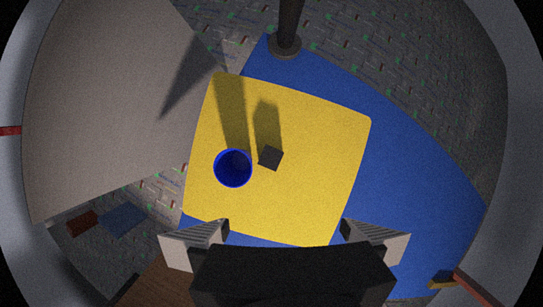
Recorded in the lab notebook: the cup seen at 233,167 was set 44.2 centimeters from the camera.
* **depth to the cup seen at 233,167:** 44.2 centimeters
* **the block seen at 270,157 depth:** 40.4 centimeters
